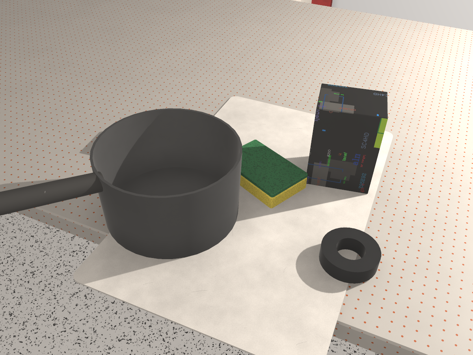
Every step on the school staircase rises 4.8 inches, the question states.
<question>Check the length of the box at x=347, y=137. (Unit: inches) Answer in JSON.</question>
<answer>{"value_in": 5.2}</answer>
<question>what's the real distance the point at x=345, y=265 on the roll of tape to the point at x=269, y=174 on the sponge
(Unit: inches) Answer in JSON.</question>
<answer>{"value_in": 6.3}</answer>
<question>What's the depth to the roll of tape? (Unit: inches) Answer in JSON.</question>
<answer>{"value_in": 19.5}</answer>
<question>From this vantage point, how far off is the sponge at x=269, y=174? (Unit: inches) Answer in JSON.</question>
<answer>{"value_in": 23.6}</answer>
